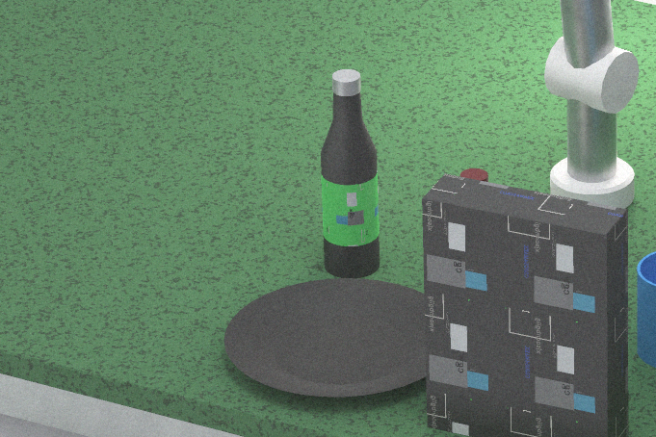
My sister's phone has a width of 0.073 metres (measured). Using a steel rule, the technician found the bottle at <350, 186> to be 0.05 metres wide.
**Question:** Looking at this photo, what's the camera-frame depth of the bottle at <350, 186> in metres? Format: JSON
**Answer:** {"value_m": 4.51}

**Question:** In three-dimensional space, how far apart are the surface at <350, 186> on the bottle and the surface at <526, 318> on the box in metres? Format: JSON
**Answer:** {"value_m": 0.34}

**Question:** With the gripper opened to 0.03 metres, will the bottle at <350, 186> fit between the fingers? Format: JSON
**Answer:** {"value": false}

